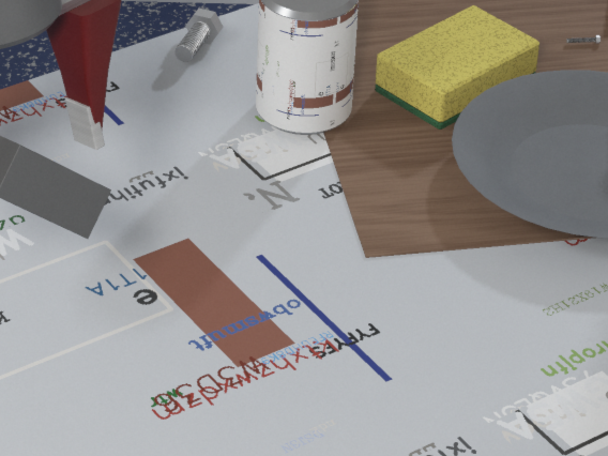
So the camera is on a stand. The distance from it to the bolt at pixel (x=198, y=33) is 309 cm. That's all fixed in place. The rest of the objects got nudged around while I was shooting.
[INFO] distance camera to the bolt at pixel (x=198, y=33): 309 cm.
